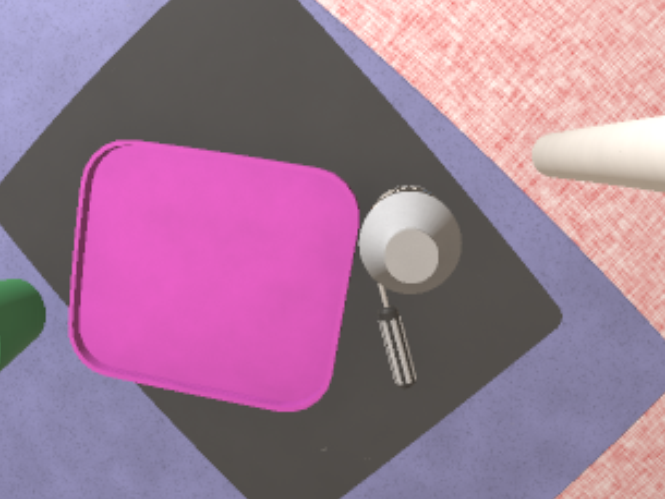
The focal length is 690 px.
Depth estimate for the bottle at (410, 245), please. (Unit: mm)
376 millimetres.
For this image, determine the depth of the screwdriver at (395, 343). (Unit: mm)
Somewhere near 570 millimetres.
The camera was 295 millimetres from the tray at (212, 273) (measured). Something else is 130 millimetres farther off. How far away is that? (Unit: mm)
Going by the figure you gave, it's 425 millimetres.
